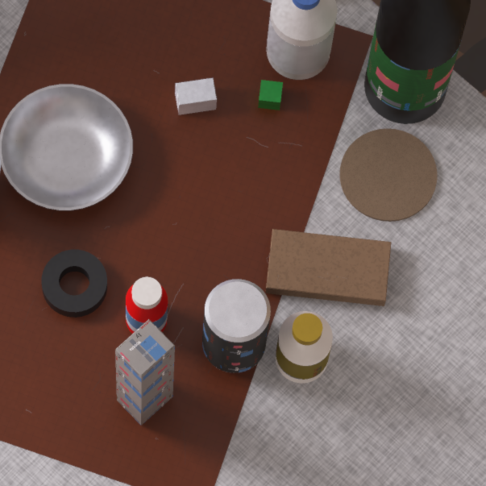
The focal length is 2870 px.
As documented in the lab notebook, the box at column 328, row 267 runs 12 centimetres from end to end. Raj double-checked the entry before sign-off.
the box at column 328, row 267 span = 12 centimetres
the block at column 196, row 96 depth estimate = 294 centimetres
